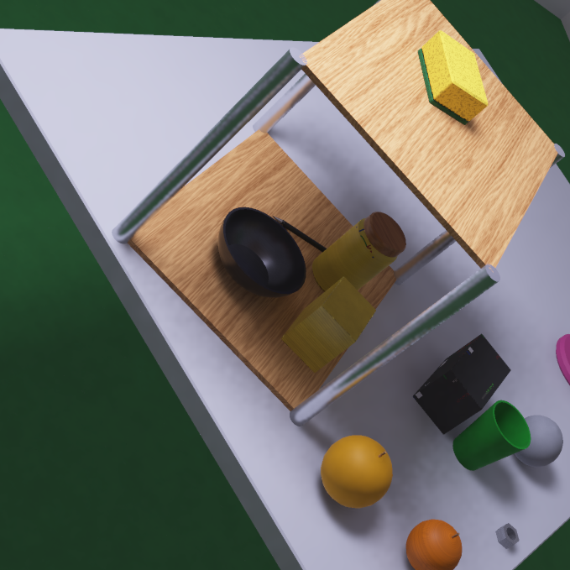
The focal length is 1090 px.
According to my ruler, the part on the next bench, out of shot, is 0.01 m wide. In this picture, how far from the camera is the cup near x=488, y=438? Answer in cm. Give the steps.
Physical size ~ 5.9 cm
Edges: (474, 420), (506, 456)
Apparent size = sqrt((506 - 474)**2 + (456 - 420)**2) = 48 px
Distance = focal length * physical size / apparent size = 1090 * 5.9 / 48 = 134.0 cm
